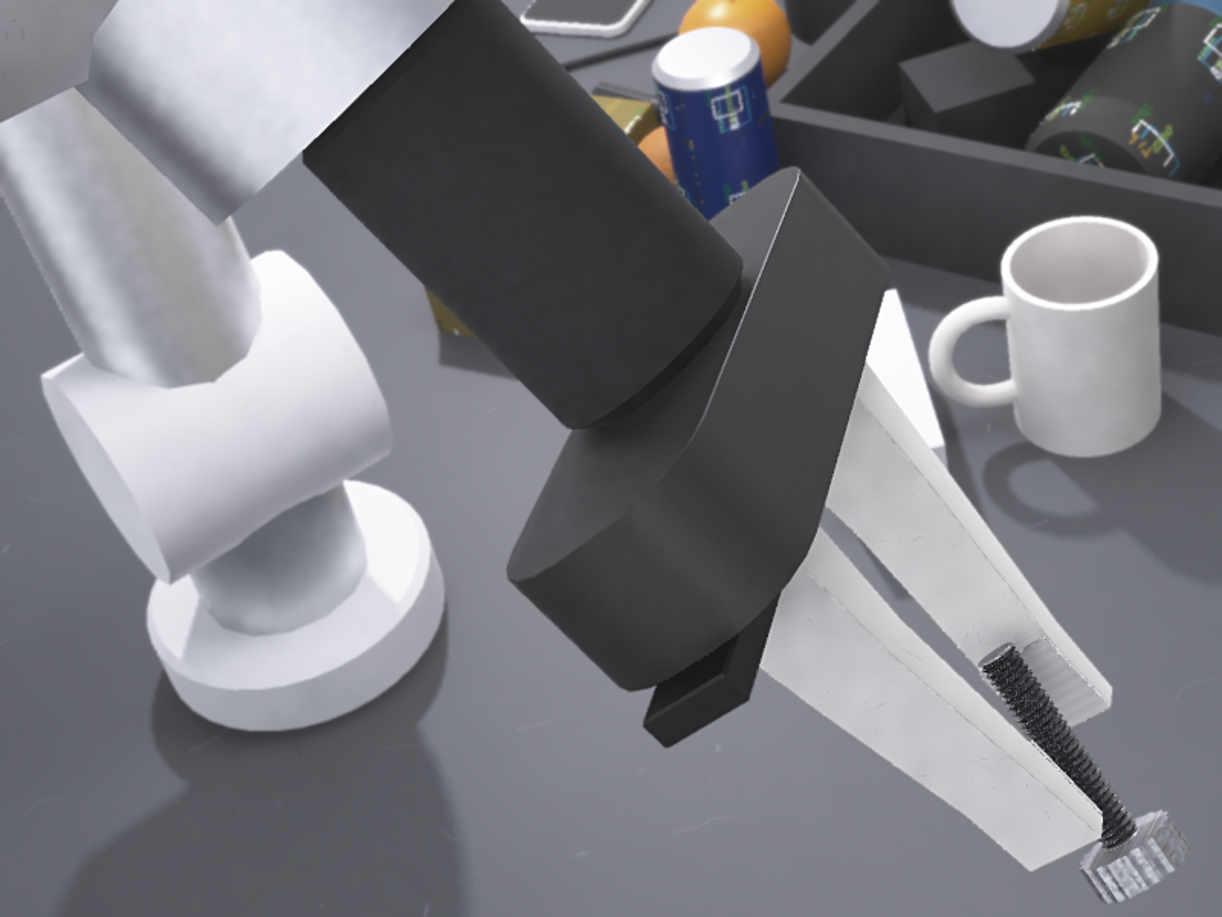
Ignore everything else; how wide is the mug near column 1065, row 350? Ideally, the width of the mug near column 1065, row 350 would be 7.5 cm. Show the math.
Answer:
Depth ~ 90.3 cm
Edge pixels: (934, 336), (1158, 336)
Size in pixels = 1158 - 934 = 224 px
Focal length ~ 2050 px
Actual size = depth * size in pixels / focal length = 90.3 * 224 / 2050 = 9.9 cm
